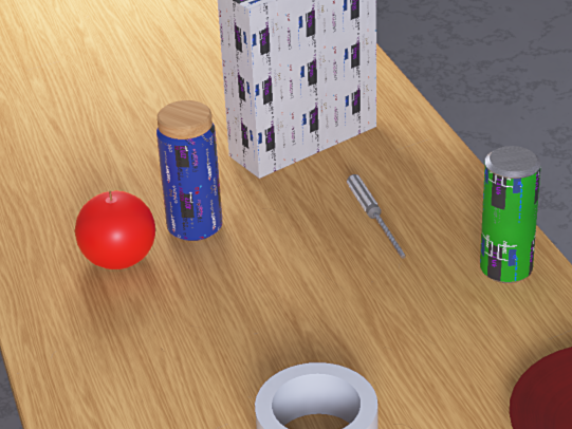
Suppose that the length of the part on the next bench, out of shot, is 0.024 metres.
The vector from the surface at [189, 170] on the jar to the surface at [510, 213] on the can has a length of 0.3 metres.
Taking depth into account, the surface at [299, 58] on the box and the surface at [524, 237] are 0.3 metres apart.
